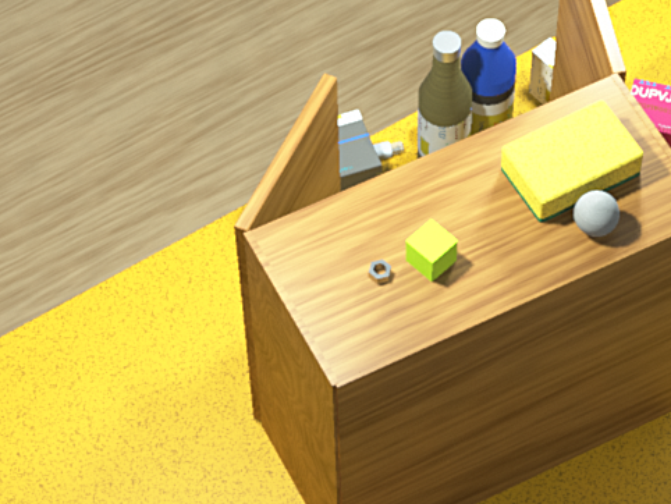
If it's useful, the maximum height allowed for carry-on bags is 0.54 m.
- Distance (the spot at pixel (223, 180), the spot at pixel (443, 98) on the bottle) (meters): 1.03
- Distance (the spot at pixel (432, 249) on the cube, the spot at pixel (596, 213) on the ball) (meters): 0.16
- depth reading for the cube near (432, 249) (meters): 2.18
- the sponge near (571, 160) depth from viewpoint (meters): 2.23
